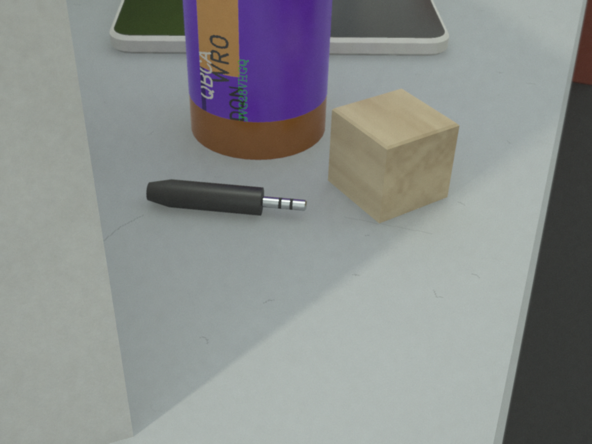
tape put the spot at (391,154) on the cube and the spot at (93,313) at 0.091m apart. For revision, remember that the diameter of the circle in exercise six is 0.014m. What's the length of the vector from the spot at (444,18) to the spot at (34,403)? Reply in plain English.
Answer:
It comes to 0.241m.
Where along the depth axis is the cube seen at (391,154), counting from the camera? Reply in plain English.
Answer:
Depth: 0.192m.
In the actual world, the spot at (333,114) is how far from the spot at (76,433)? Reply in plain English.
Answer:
Straight line: 0.105m.
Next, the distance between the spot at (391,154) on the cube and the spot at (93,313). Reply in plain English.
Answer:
Straight line: 0.091m.
